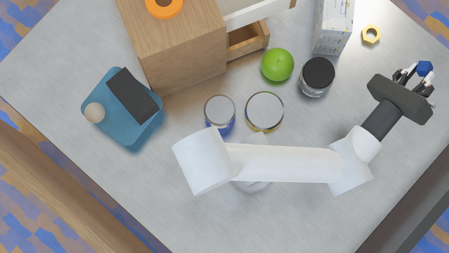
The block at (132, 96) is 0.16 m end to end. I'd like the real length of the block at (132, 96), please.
That's given as 0.16 m.
